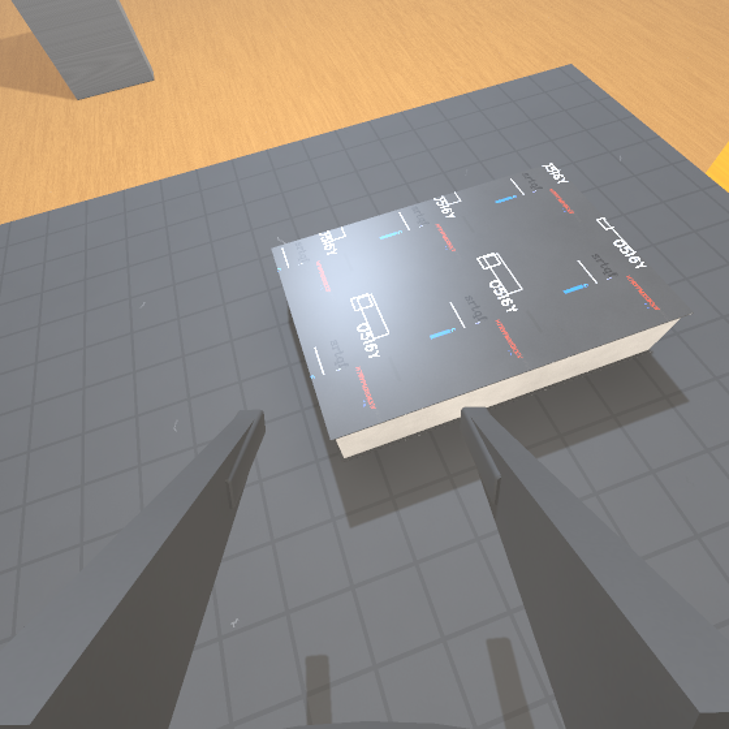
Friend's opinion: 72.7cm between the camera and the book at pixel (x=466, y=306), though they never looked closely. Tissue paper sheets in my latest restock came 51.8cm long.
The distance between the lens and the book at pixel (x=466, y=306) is 20.1cm.
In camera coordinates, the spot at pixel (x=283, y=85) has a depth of 186.1cm.
